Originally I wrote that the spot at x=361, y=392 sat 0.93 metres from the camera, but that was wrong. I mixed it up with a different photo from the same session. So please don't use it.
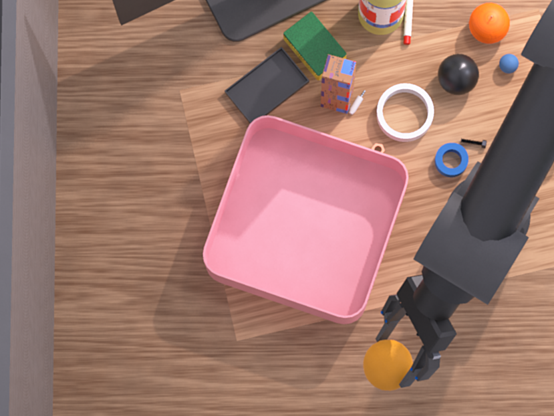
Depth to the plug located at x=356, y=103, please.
3.08 metres
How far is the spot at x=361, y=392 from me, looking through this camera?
3 metres
